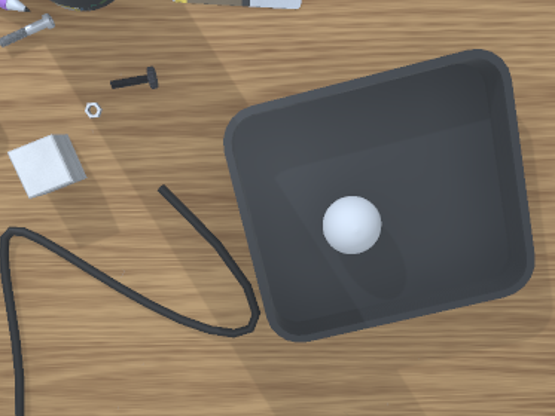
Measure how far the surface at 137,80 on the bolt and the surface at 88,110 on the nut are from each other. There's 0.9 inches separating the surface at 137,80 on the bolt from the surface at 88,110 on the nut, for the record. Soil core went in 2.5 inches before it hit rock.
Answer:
0.9 inches
